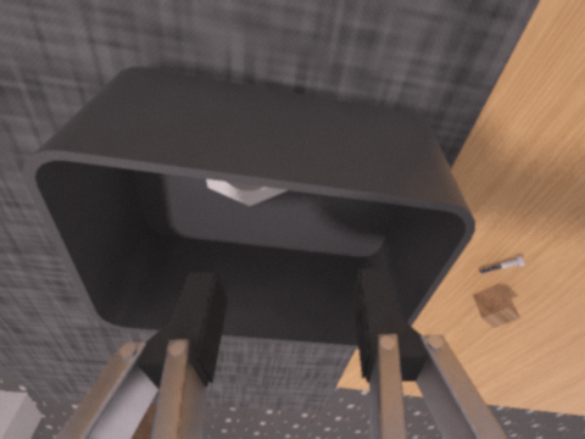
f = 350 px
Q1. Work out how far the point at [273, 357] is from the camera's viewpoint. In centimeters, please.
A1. Somewhere near 34.9 cm.

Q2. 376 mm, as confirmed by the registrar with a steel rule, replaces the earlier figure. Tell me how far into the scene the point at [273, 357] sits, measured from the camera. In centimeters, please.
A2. It's 37.6 cm, as stated.

